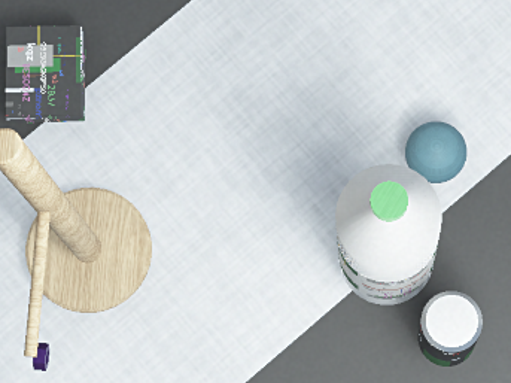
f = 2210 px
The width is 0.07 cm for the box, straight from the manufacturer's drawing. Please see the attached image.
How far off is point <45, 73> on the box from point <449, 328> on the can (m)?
0.46 meters
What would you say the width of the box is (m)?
I think there's been a mix-up: it looks like 0.07 meters, not 0.07 cm.
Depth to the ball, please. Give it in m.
2.02 meters
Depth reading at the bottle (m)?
1.78 meters
